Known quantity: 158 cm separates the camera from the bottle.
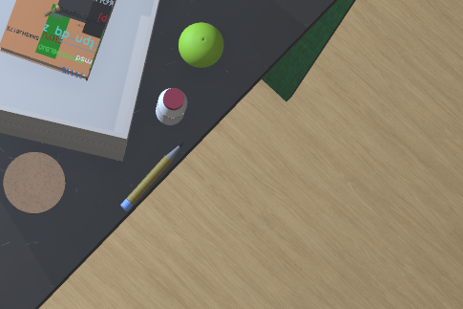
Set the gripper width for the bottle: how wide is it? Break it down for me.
Distance = 158.0 cm (as stated)
Edge pixels: (157, 101), (184, 110)
Size in the image = sqrt((184 - 157)^2 + (110 - 101)^2) = 28 px
Focal length ≈ 1420 px
Actual size = distance * size in the image / focal length = 158.0 * 28 / 1420 = 3.1 cm
